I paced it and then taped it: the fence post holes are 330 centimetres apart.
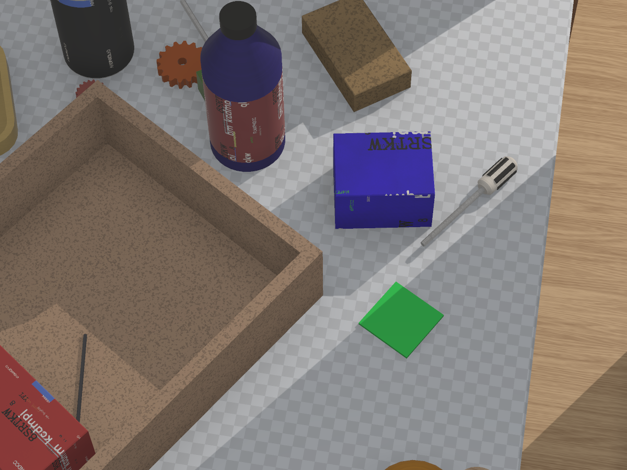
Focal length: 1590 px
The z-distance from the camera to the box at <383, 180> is 135 centimetres.
